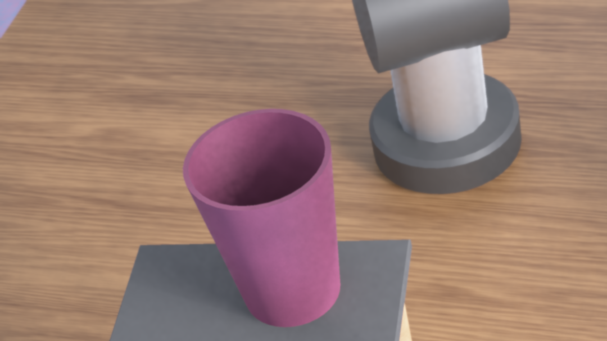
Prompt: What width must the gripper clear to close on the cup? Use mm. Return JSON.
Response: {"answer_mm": 68}

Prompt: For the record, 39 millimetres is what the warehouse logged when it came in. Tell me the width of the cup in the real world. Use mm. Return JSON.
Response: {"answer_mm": 39}

